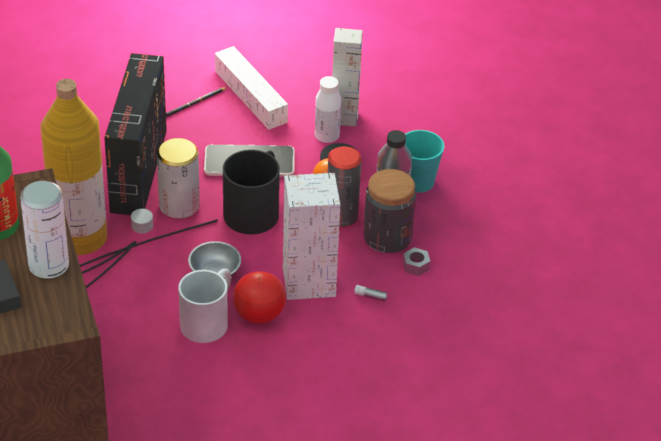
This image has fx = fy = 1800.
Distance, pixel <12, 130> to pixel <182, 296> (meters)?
~0.57 meters
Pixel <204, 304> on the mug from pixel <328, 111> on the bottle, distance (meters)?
~0.5 meters
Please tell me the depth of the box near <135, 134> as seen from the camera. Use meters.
~2.82 meters
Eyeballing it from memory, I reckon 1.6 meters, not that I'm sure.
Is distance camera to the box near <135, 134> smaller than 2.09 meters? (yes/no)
No
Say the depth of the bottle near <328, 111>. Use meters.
~3.02 meters
